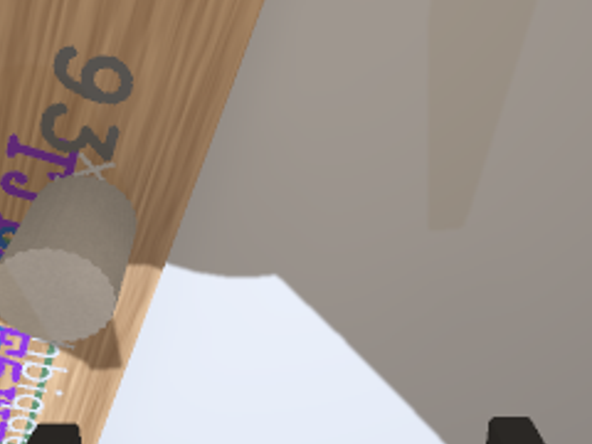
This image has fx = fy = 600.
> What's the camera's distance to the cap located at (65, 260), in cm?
9.3
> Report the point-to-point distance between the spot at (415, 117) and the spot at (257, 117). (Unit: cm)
3
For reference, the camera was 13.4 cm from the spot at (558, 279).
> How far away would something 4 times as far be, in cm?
53.6
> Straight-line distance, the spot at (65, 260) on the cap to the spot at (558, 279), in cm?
10.3
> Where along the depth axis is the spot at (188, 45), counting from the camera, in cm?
9.6
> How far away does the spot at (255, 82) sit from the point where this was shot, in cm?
10.3
